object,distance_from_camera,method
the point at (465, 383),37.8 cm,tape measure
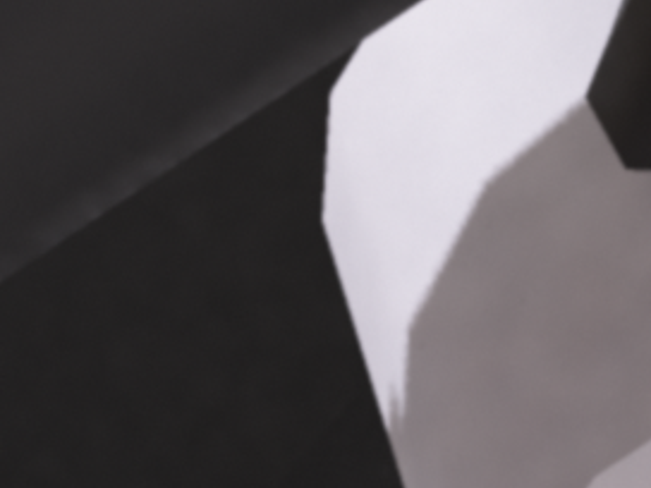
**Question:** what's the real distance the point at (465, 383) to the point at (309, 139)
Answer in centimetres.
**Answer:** Around 24 centimeters.

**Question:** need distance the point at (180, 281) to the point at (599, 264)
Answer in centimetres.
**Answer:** Around 23.3 centimeters.

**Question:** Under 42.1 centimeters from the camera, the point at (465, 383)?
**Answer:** Yes.

